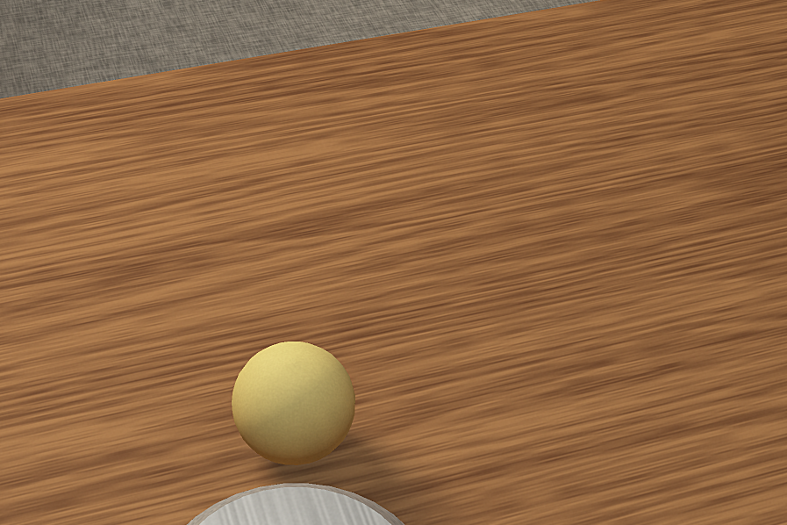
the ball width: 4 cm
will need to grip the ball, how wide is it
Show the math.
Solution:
True span = 4.0 cm, as given
So the width is 4.0 cm.
